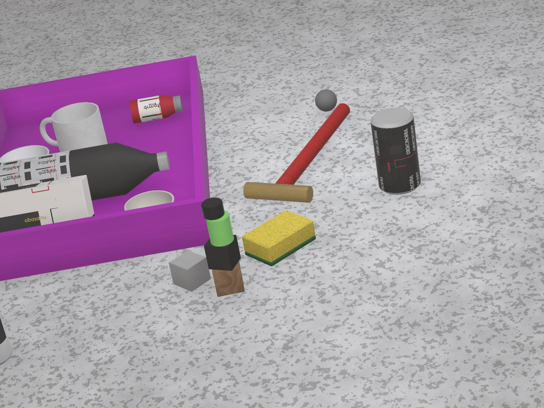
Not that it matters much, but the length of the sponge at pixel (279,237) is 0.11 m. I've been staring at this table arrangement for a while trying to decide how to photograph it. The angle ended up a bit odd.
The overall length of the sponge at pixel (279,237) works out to 0.11 m.
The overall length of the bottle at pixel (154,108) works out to 0.1 m.
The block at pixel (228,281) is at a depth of 1.78 m.
